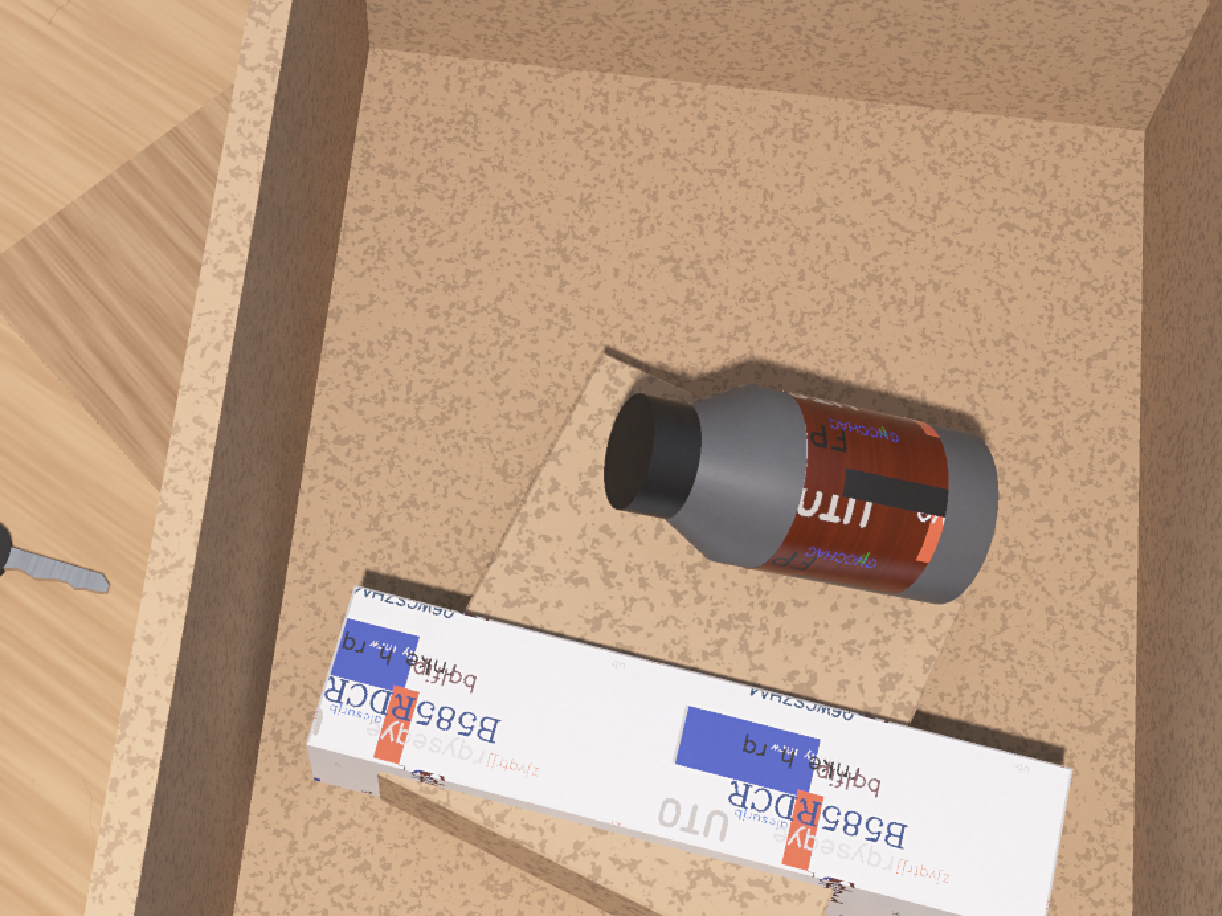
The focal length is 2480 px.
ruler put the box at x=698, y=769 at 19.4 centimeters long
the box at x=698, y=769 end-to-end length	19.4 centimeters.
